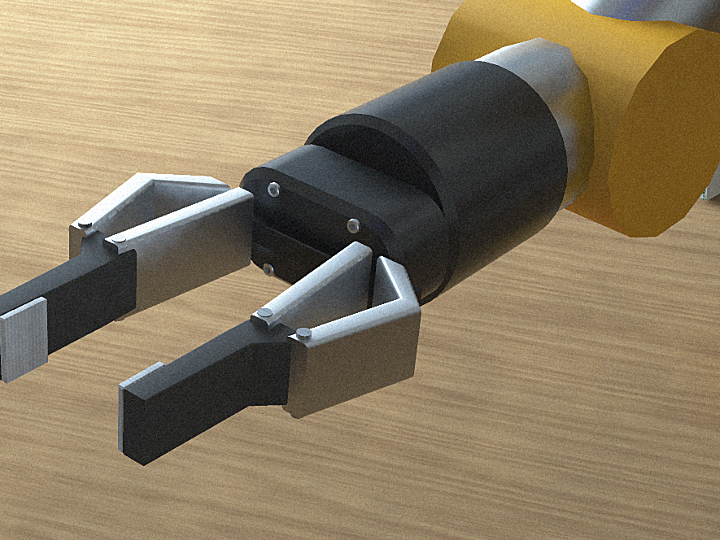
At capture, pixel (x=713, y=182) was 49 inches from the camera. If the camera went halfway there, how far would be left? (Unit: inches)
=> 24.5 inches
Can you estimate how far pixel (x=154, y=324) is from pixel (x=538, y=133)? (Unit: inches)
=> 21.7 inches
